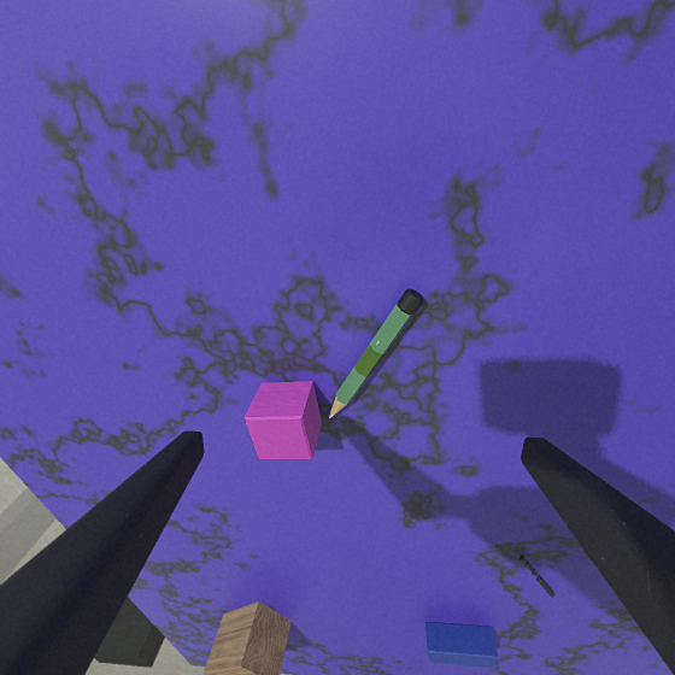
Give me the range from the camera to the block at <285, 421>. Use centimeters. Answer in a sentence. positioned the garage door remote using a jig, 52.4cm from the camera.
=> The distance from the camera to the block at <285, 421> is 18.7cm.
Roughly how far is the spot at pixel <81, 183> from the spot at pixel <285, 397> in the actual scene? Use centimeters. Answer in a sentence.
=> The direct distance between the spot at pixel <81, 183> and the spot at pixel <285, 397> works out to 14.3cm.
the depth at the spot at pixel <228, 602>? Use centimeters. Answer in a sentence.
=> The z-distance from the camera to the spot at pixel <228, 602> is 37.3cm.
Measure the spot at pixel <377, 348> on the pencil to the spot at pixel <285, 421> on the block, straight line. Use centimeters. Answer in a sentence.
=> Measured point to point, the spot at pixel <377, 348> on the pencil and the spot at pixel <285, 421> on the block are 6.1cm apart.
